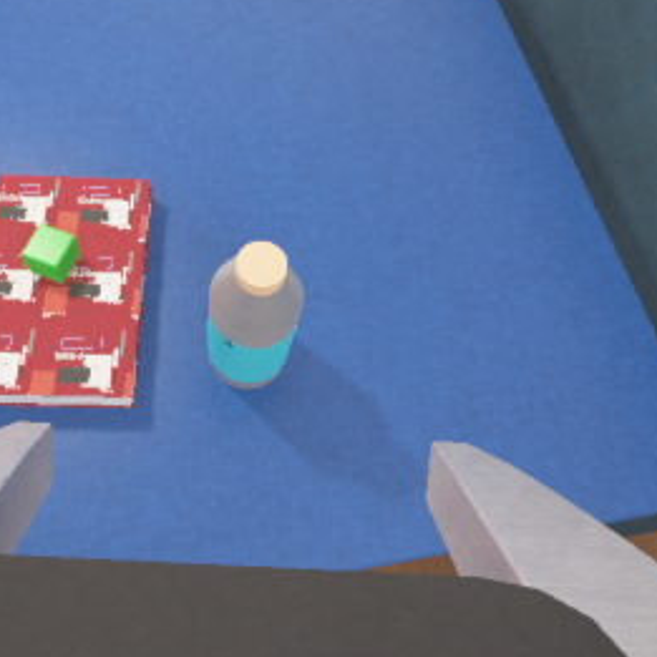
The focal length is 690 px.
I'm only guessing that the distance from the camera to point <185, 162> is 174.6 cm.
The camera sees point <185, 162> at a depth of 59.6 cm.
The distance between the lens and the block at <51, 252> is 48.2 cm.
